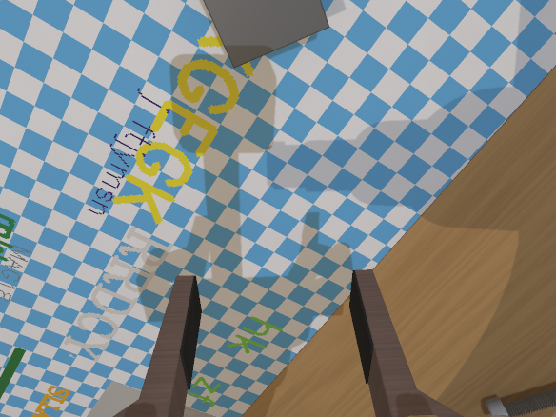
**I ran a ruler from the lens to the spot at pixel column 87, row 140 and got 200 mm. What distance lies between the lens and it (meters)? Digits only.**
0.2

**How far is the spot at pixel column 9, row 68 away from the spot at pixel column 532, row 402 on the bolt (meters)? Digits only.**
0.349

